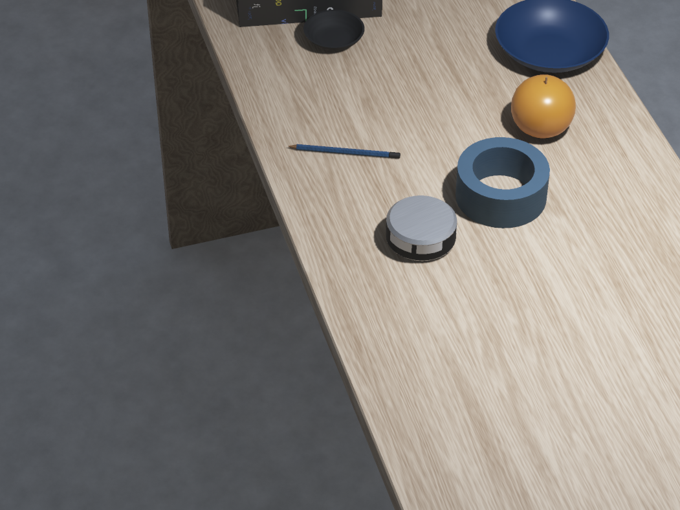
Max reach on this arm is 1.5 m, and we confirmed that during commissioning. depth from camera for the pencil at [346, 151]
Around 2.26 m
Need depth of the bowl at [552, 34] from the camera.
Around 2.43 m
